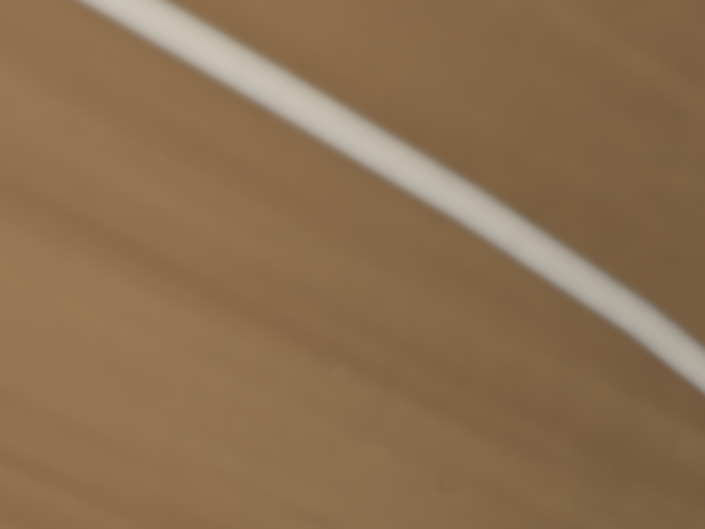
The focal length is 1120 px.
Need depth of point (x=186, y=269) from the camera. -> 10 centimeters.
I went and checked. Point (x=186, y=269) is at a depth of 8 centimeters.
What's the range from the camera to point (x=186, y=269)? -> 8 centimeters.
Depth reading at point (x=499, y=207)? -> 8 centimeters.
